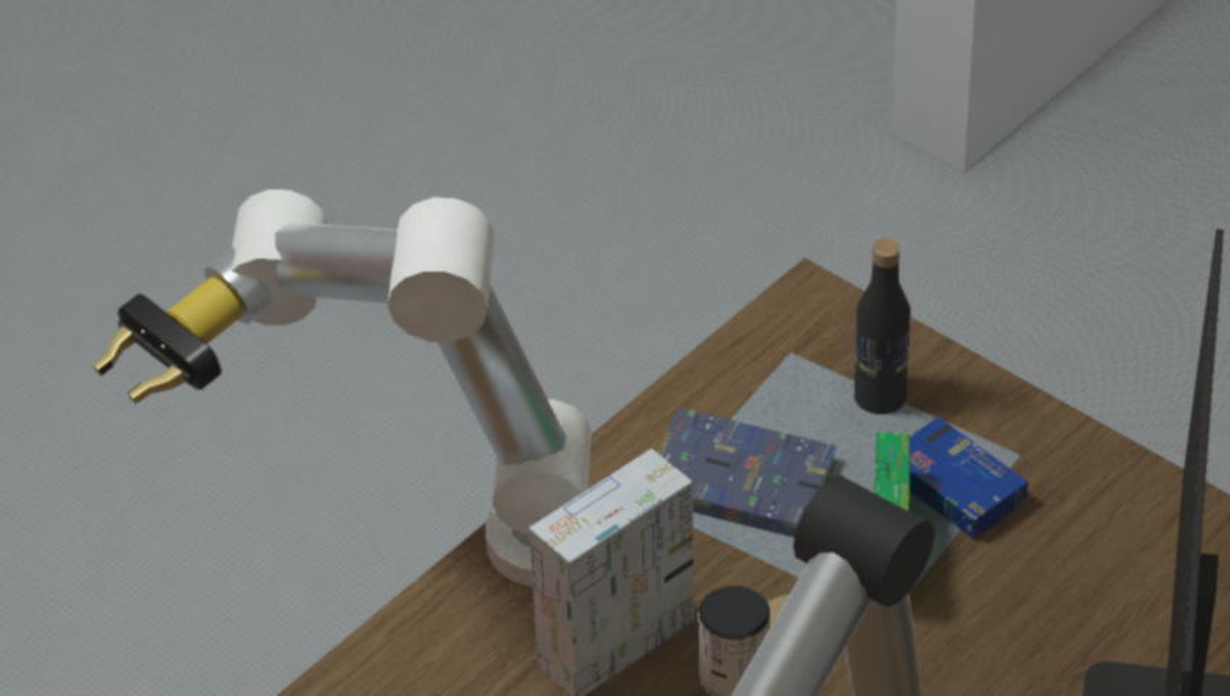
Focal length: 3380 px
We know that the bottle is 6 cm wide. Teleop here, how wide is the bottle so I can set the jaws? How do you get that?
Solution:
True span = 6.0 cm (your figure)
No estimate is needed, so the answer is 6.0 cm.
